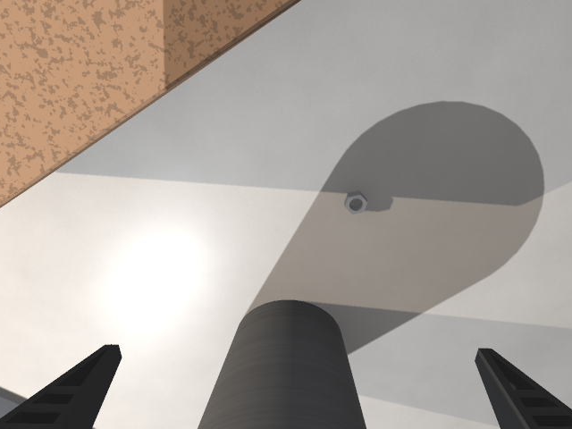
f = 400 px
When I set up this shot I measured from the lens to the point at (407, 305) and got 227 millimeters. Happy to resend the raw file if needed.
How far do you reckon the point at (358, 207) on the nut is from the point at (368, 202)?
about 6 millimeters
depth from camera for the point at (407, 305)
227 millimeters
